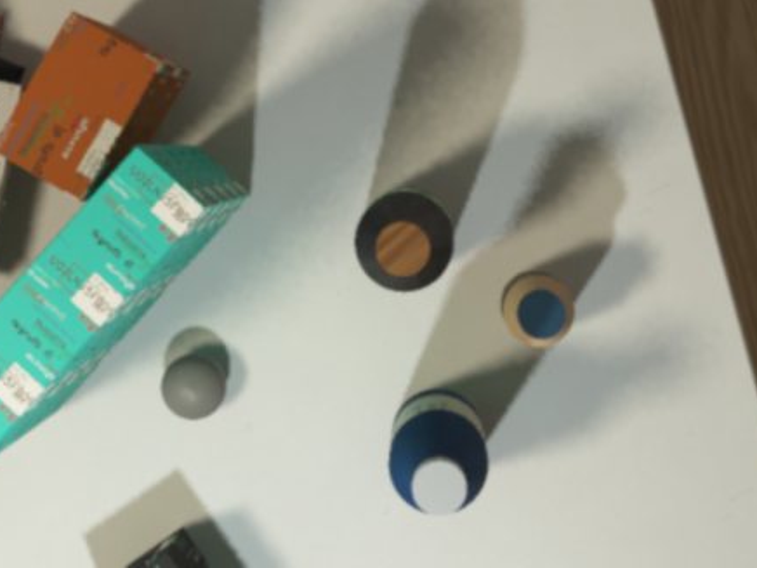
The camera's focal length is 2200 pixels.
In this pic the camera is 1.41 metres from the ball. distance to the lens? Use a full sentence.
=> The depth of the ball is 1.41 metres.
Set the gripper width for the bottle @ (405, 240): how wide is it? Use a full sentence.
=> The bottle @ (405, 240) has a width of 0.06 metres.
